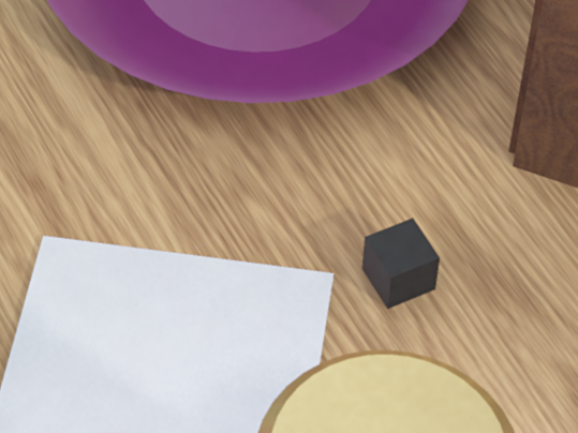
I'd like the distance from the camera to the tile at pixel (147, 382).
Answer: It's roughly 60.8 cm from the lens.
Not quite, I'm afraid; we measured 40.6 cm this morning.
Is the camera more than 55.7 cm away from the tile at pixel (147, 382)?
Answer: No.
